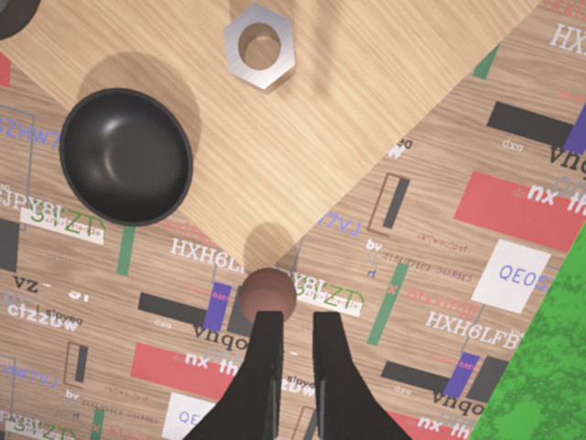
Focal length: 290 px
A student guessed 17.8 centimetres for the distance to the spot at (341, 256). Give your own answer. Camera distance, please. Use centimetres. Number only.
21.3
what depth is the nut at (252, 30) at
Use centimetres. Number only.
17.1
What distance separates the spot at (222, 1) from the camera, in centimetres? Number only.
17.9
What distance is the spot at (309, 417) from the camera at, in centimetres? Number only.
24.6
